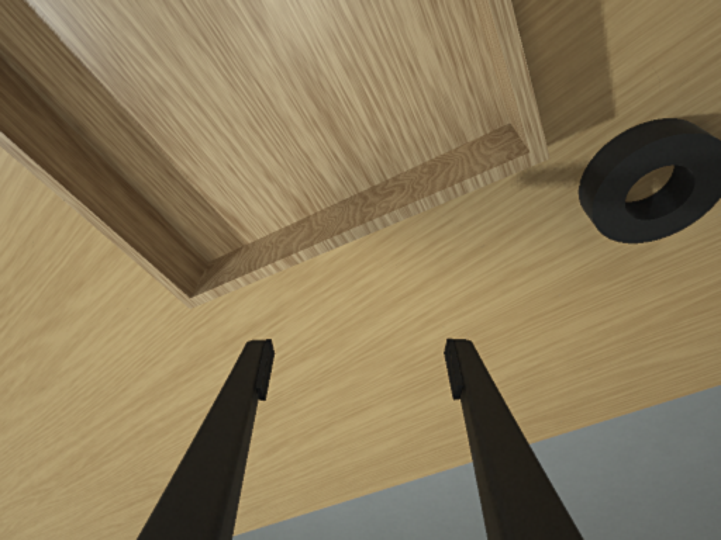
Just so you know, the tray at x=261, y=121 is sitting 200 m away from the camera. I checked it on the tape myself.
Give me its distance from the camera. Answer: 200 m can't be right. It looks like about 202 millimetres.
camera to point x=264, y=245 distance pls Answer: 241 millimetres.
